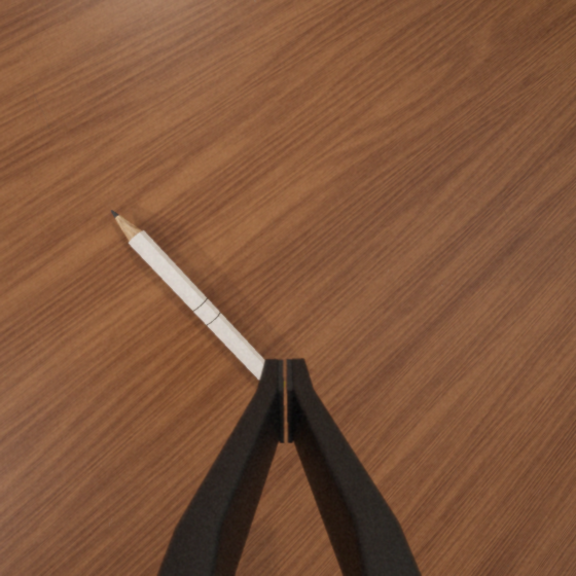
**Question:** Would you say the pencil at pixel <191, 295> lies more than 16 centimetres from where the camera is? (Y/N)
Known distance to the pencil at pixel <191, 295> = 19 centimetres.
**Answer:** Y

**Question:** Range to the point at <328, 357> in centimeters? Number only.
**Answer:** 22

